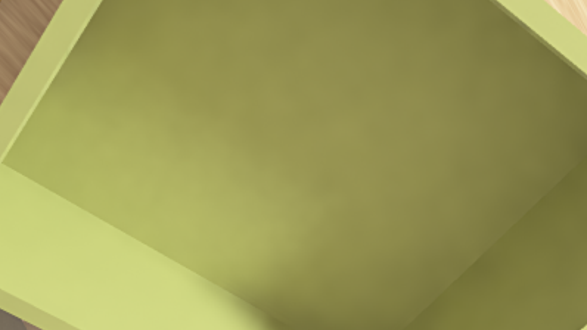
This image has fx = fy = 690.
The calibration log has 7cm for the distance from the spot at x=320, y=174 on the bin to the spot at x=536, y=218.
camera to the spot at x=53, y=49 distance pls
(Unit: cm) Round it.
Depth: 14cm.
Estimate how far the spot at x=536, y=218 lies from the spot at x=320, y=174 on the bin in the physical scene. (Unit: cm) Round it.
It comes to 7cm.
